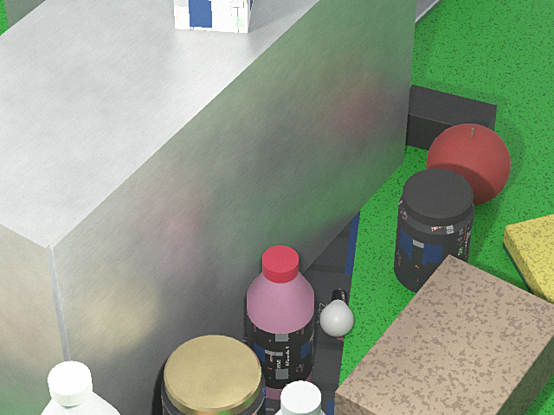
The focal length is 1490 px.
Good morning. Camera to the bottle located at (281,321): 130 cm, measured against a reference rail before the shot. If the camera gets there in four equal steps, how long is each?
It works out to 32.5 cm.
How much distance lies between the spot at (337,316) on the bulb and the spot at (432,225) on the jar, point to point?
Measured in 3D, the distance from the spot at (337,316) on the bulb to the spot at (432,225) on the jar is 12.5 cm.
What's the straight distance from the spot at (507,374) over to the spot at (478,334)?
Measured point to point, the spot at (507,374) and the spot at (478,334) are 5.1 cm apart.
